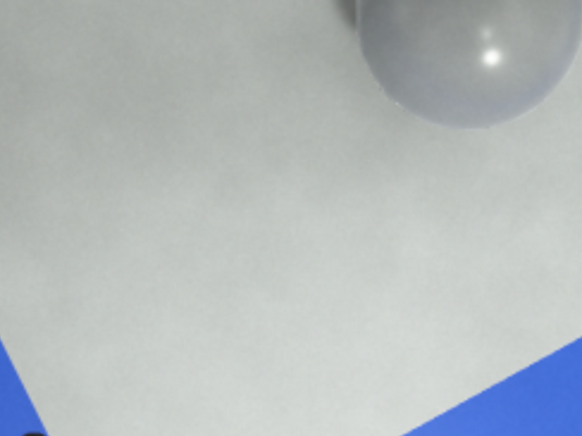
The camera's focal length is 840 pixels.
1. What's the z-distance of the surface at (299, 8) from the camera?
26.6 cm
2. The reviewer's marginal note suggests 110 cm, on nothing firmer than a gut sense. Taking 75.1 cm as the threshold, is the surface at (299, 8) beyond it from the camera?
no
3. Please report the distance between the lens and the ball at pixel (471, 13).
20.8 cm
